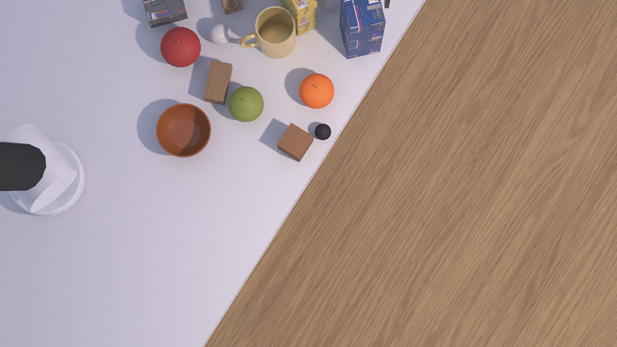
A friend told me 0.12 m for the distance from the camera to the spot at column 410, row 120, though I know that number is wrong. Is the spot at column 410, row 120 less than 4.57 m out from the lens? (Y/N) Y
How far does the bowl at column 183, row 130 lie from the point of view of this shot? 2.61 m
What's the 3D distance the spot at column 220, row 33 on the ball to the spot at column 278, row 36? 0.12 m
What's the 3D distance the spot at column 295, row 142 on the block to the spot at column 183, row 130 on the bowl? 0.22 m
